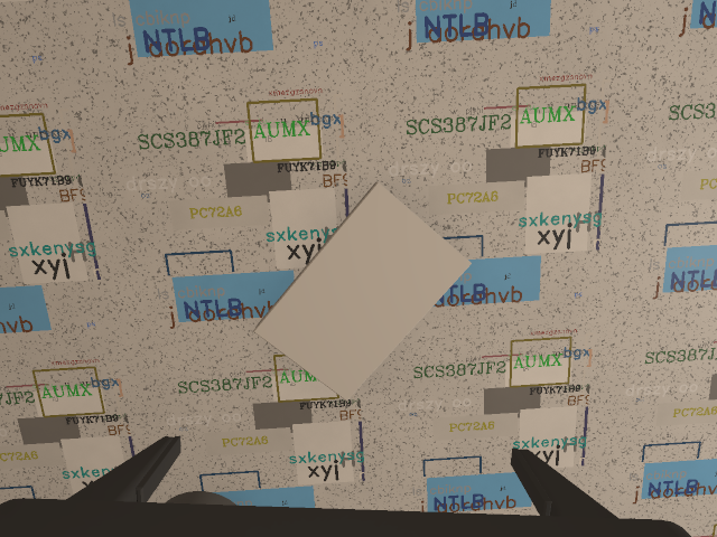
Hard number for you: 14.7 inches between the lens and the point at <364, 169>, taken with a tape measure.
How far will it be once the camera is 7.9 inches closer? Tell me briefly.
That would be 6.8 inches.
